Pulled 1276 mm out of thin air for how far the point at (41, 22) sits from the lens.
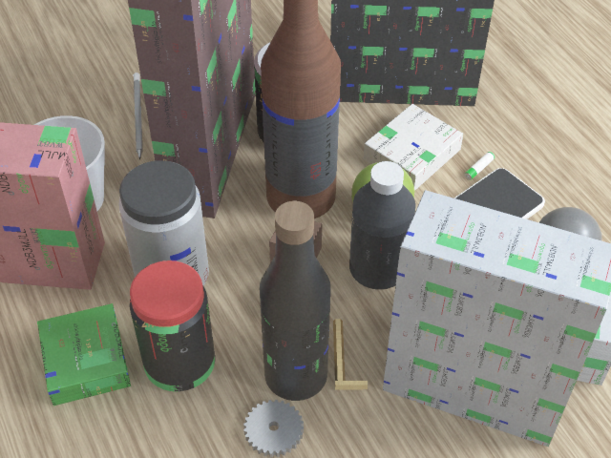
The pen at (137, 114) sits 1135 mm from the camera.
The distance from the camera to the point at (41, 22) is 1253 mm.
